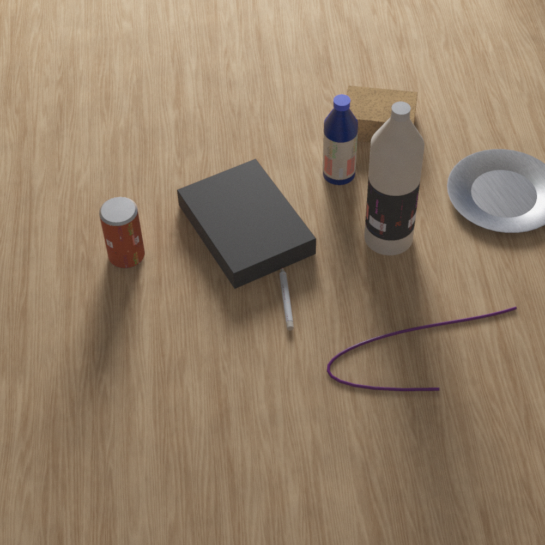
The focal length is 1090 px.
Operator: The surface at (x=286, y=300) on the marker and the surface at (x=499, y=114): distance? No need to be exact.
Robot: around 0.6 m
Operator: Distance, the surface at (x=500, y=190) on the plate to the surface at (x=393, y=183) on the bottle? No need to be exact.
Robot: around 0.3 m
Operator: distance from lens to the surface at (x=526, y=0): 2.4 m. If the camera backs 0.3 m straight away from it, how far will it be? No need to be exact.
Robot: 2.7 m
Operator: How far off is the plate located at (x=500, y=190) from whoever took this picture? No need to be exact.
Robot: around 2 m
